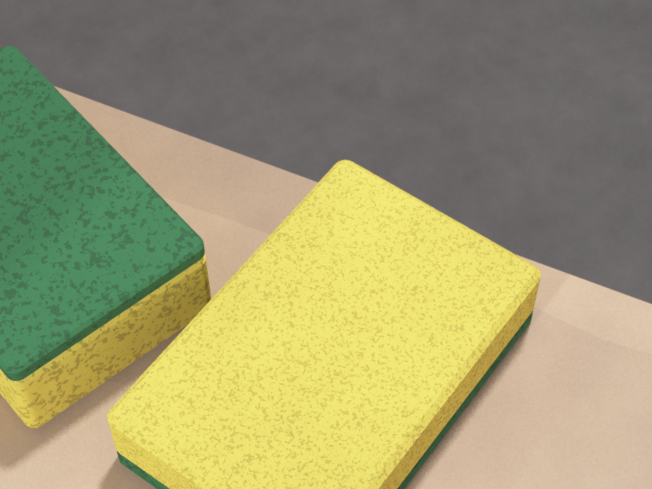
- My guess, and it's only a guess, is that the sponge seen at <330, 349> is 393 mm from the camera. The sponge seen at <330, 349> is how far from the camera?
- Approx. 377 mm
